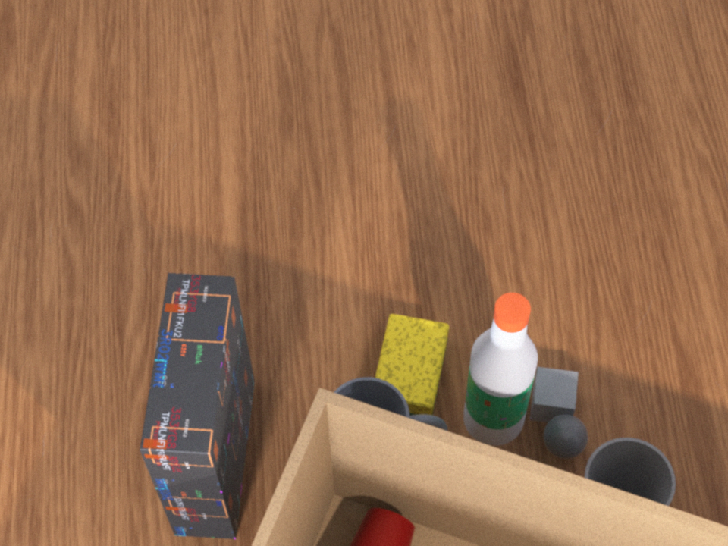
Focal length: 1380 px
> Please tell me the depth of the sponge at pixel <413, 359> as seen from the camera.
The depth of the sponge at pixel <413, 359> is 54 inches.
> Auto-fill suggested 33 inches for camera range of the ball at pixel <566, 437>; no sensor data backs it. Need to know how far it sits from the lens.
In camera coordinates, the ball at pixel <566, 437> has a depth of 52 inches.
